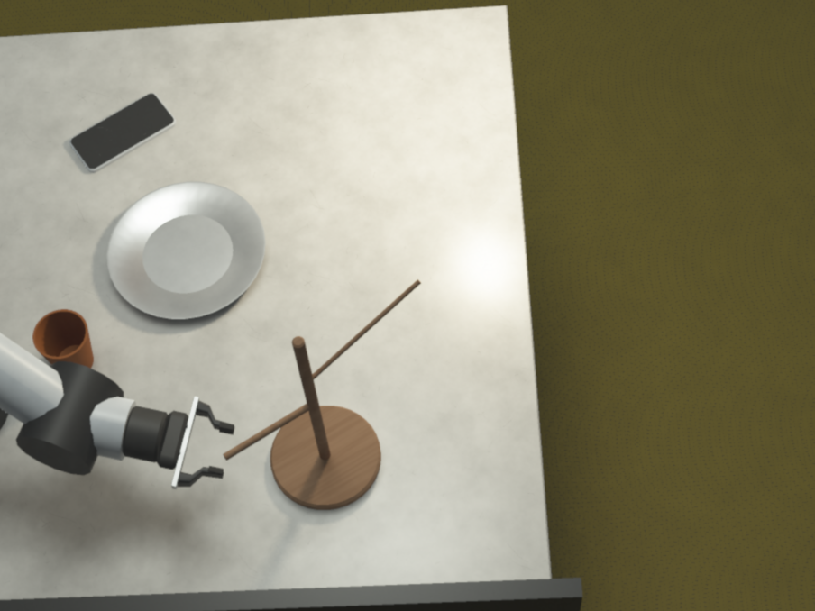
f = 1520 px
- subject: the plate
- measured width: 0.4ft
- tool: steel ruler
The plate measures 0.4ft across.
